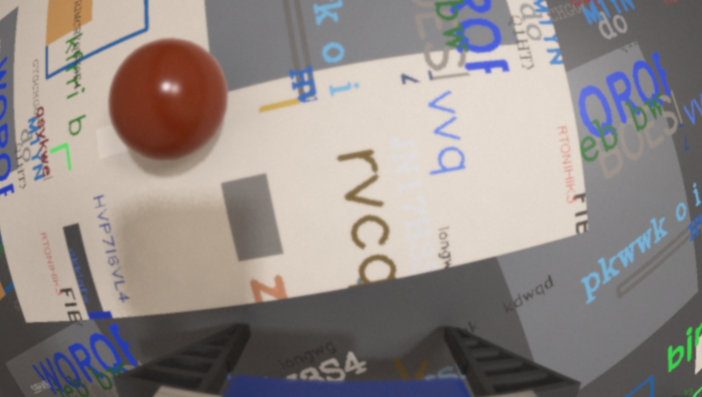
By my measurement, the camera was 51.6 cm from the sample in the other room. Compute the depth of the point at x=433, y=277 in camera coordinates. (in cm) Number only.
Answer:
11.9
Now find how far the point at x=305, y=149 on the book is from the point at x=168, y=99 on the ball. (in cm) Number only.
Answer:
4
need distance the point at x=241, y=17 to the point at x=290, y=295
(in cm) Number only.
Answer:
8.3
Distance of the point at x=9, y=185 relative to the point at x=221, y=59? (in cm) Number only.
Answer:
10.5
